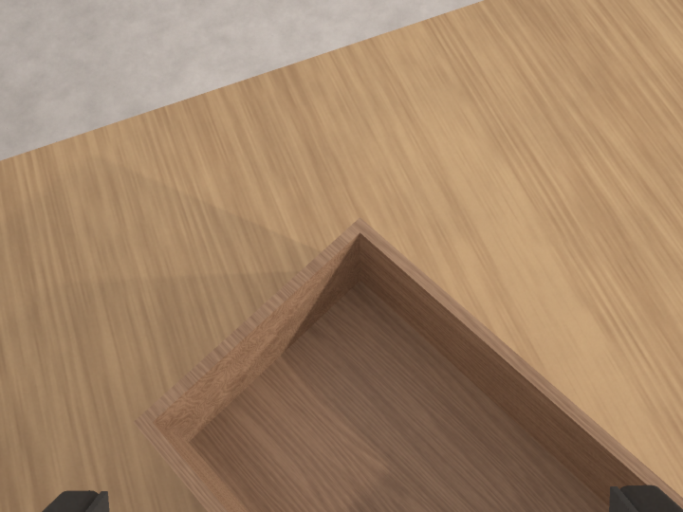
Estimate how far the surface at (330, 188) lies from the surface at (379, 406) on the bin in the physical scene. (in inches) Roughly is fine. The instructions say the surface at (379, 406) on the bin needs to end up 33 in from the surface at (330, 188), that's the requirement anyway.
It comes to 7 in.

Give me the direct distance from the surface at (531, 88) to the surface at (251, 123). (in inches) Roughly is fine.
About 10 in.

